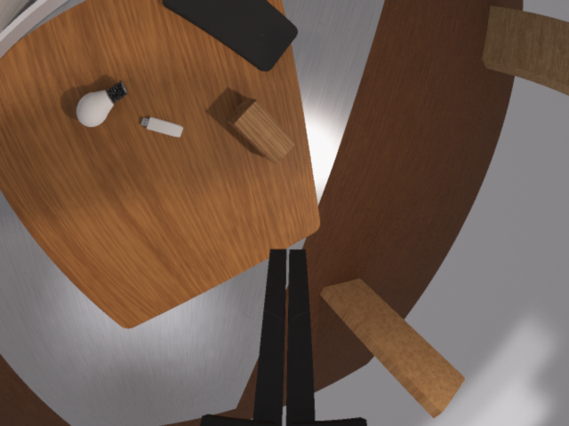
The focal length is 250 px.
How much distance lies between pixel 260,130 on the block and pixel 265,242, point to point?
~181 mm

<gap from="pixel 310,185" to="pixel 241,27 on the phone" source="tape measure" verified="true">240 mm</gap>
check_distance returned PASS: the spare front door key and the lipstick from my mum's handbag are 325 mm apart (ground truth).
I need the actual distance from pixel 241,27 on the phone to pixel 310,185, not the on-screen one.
That's given as 240 mm.

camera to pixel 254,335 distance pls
The camera is 507 mm from pixel 254,335.

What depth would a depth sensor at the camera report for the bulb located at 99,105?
The depth is 163 mm.

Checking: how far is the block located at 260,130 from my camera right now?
The depth is 260 mm.

